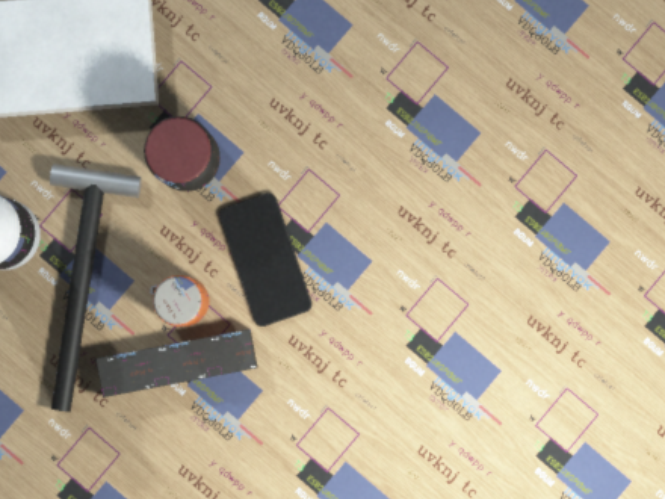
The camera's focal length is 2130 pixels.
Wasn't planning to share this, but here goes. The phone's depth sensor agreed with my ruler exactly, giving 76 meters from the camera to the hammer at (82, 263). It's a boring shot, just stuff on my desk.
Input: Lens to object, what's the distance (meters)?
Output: 76 meters can't be right. It looks like about 2.63 meters.
